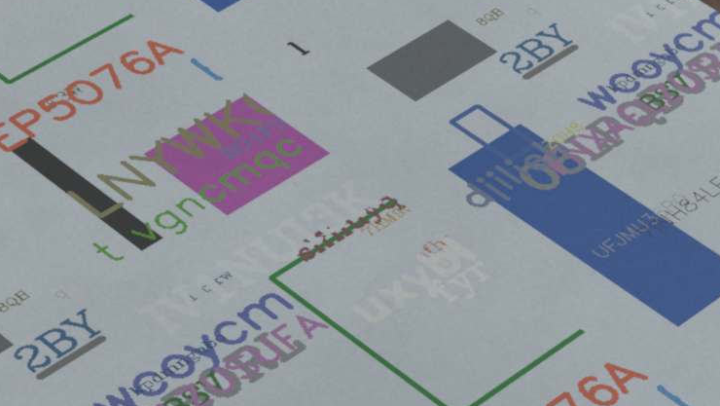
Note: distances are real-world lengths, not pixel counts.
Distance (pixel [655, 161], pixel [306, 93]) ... 0.05 m
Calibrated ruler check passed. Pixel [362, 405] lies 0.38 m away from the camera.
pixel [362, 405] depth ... 0.38 m
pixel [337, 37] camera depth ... 0.436 m
